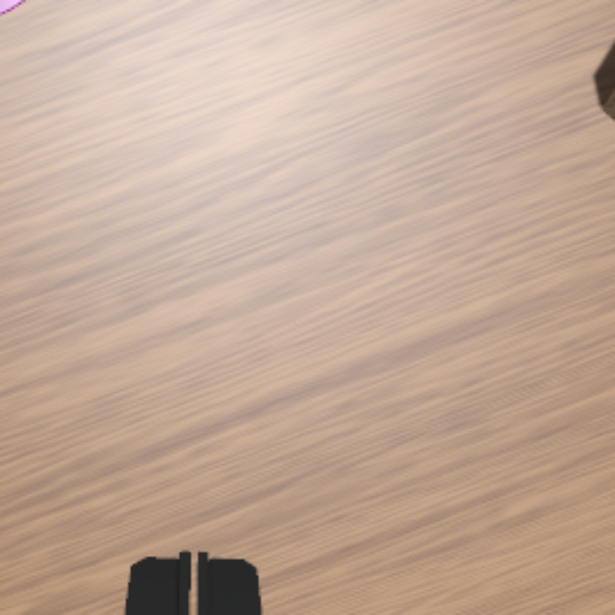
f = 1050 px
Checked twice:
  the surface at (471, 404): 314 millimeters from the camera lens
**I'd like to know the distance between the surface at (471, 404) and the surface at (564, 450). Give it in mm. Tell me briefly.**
Straight line: 44 millimeters.

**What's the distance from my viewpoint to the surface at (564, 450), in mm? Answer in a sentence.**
It's 339 millimeters away.

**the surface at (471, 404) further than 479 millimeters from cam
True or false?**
false

